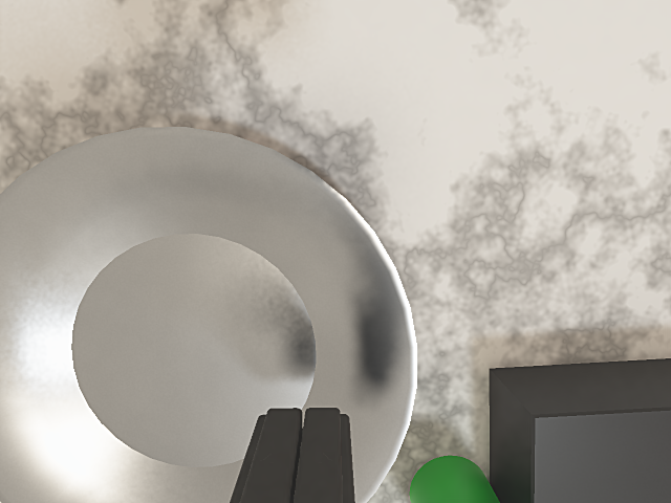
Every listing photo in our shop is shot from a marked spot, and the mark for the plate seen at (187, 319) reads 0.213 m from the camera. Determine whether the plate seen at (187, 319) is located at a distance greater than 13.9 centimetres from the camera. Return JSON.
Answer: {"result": true}
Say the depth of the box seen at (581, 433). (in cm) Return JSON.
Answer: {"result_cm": 17.6}
